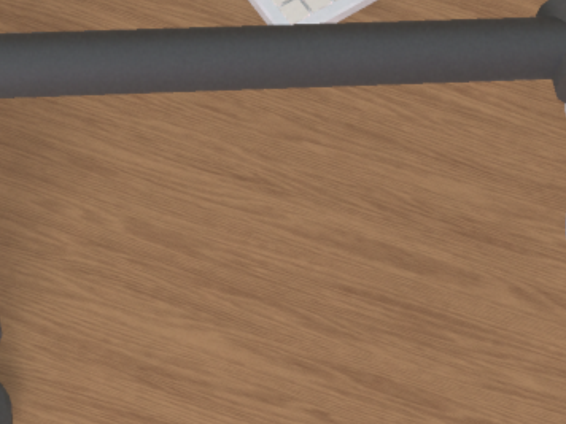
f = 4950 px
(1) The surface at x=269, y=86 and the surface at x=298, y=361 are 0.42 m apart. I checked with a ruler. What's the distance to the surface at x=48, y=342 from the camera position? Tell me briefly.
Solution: The distance from the camera to the surface at x=48, y=342 is 3.4 m.
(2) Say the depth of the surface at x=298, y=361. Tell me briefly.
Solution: Along the camera's viewing axis, the surface at x=298, y=361 is 3.4 m out.
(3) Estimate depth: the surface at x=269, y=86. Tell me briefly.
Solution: Seen from the camera, the surface at x=269, y=86 lies at a depth of 3.02 m.
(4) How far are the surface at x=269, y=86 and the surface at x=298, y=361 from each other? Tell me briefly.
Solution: The 3D distance between the surface at x=269, y=86 and the surface at x=298, y=361 comes to 0.42 m.
